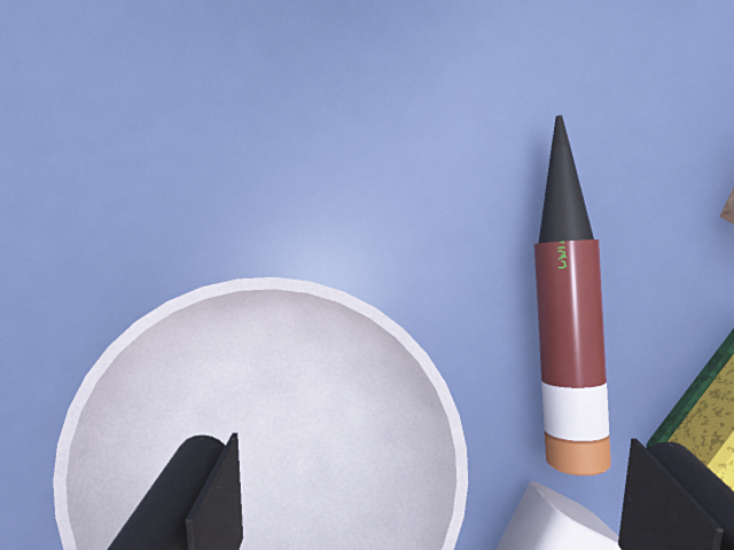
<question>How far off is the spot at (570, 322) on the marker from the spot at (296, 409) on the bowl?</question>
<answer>8.4 cm.</answer>
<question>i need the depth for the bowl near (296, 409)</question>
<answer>15.3 cm.</answer>
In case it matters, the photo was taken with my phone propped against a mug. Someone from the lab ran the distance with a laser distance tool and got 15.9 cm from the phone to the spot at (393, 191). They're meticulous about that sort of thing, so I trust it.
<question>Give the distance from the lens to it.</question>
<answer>15.9 cm.</answer>
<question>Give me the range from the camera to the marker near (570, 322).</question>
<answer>14.6 cm.</answer>
